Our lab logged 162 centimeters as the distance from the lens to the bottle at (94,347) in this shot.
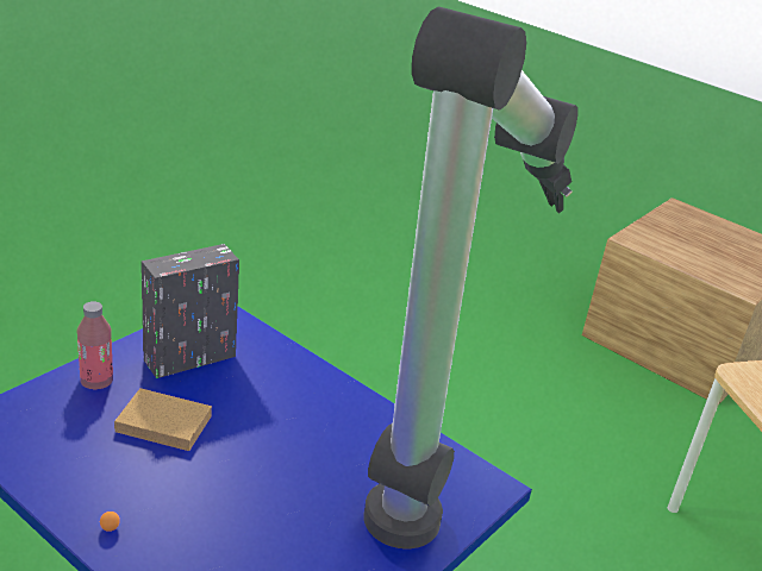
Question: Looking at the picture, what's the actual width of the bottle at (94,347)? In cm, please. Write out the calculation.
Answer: Distance = 162.0 cm (your figure)
Opposite edges: (77, 346), (111, 344)
Size in pixels = √((111 - 77)² + (346 - 344)²) = 34 px
Focal length ≈ 970 px
Physical size = distance × size in pixels / focal length = 162.0 × 34 / 970 = 5.7 cm
